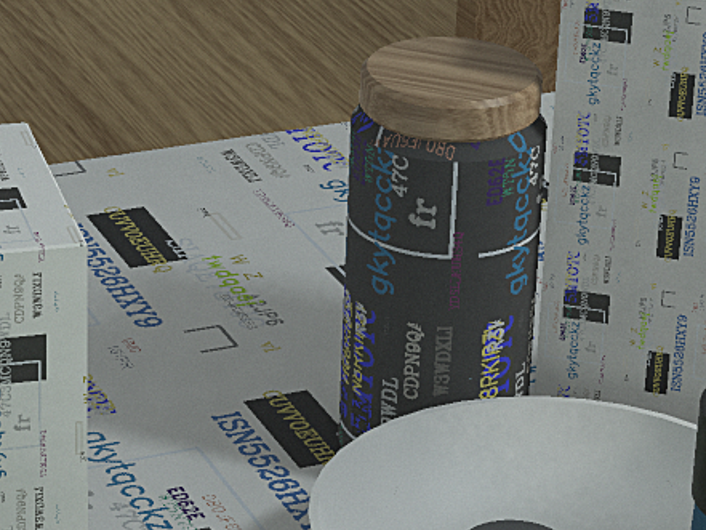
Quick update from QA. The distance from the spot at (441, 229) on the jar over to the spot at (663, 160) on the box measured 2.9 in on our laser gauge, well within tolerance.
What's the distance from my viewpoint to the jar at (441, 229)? Roughly 38.4 in
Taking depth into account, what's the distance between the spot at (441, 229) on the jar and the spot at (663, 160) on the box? 2.9 in
